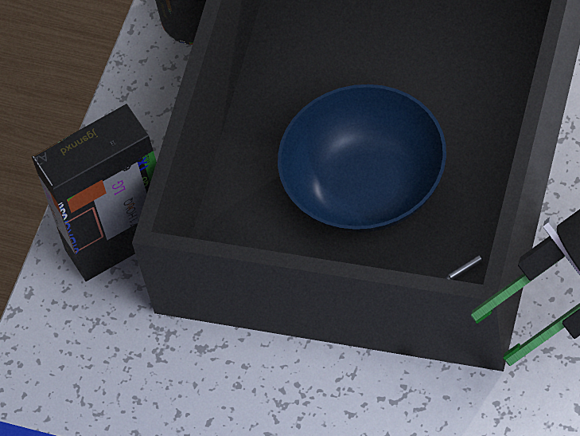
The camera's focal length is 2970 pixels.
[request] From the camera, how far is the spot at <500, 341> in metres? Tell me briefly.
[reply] About 2.39 m from the camera.
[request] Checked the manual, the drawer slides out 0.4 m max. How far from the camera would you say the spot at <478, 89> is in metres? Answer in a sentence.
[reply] I'd say 2.57 m.
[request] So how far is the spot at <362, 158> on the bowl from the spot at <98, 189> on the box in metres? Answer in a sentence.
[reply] That's roughly 0.25 m.
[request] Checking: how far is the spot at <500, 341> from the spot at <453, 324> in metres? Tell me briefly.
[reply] Looks like 0.04 m.
